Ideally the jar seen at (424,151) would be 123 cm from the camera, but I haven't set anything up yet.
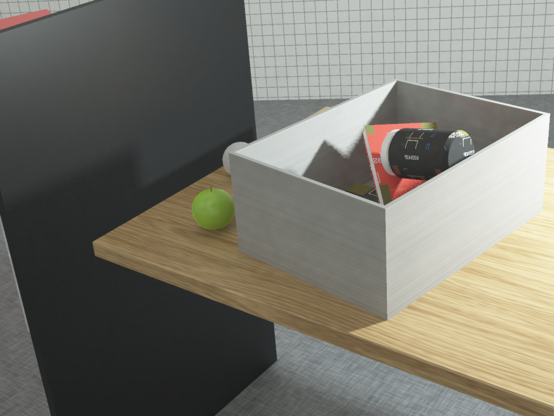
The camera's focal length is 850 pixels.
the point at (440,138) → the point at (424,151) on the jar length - 3 cm
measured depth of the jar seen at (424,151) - 124 cm
